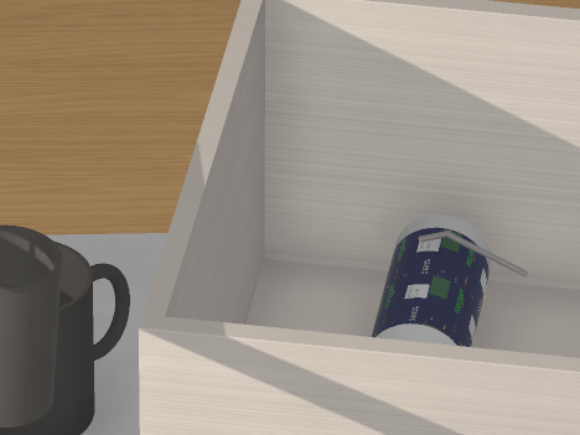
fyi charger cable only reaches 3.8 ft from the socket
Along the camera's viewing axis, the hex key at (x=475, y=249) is 14 ft out.
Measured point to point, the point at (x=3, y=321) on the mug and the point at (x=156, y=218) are 5 ft apart.
